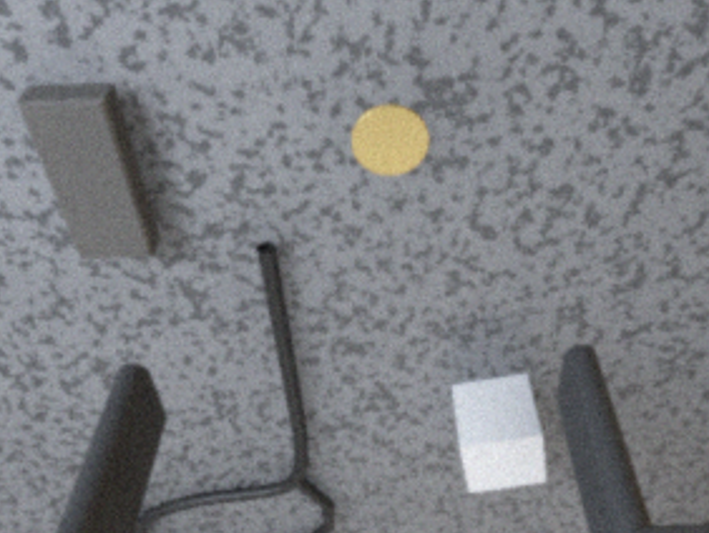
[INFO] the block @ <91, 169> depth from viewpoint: 220 millimetres
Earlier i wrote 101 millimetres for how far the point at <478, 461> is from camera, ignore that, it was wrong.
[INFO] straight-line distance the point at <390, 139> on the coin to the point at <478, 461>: 140 millimetres
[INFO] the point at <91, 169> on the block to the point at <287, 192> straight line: 61 millimetres
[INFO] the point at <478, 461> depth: 282 millimetres
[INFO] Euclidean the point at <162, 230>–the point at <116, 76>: 56 millimetres
